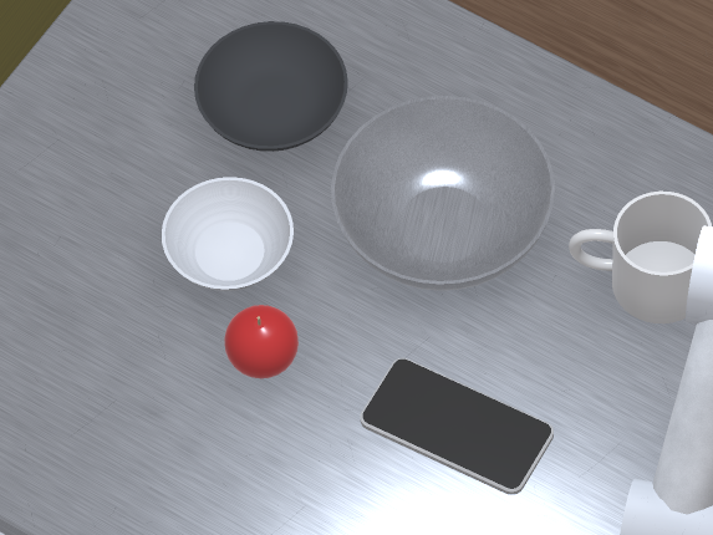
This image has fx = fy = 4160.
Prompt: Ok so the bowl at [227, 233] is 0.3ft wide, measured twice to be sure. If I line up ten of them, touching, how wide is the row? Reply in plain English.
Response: Going by the figure you gave, it's 3ft.

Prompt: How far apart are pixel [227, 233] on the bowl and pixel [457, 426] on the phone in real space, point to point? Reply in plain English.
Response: Straight line: 0.7ft.

